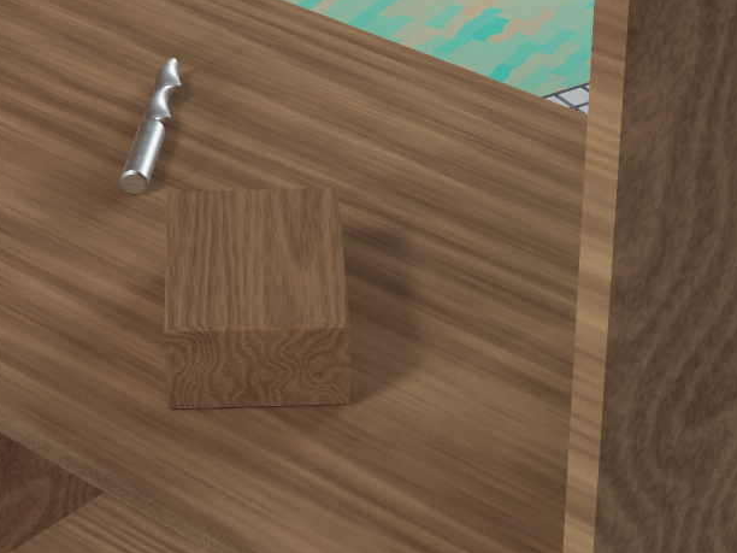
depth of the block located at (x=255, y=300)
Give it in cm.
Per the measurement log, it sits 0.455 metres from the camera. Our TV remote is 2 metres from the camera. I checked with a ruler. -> 45.5 cm
